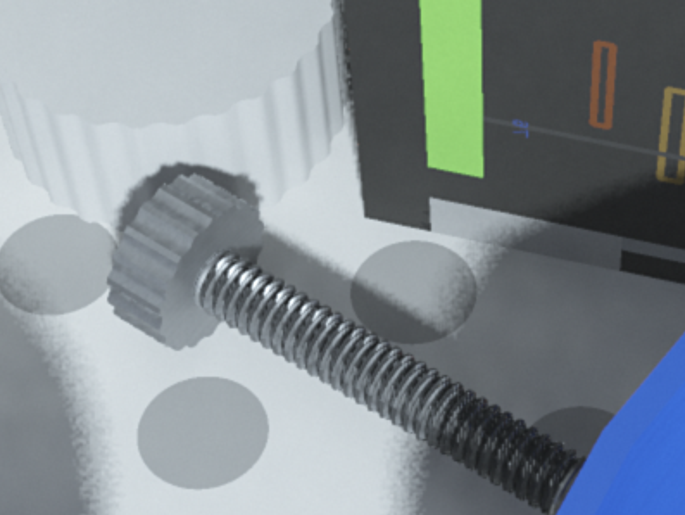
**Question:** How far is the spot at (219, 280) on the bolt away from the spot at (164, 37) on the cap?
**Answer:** 3.2 cm.

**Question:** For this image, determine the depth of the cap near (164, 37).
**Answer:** 25.2 cm.

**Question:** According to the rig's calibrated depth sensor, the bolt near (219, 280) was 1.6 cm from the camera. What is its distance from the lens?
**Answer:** I think there's been a mix-up: it looks like 24 cm, not 1.6 cm.

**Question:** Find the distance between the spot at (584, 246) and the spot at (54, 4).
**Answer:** 7 cm.

